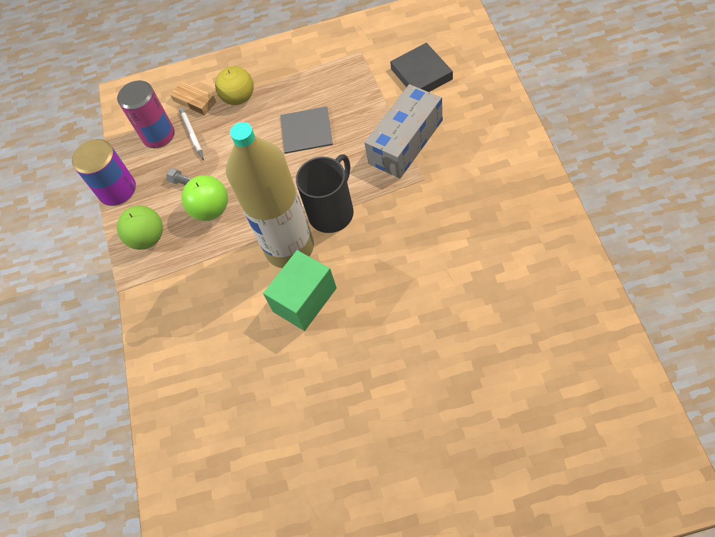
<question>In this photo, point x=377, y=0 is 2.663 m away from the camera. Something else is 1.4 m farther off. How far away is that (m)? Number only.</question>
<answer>4.063</answer>
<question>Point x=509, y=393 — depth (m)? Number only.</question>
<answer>1.062</answer>
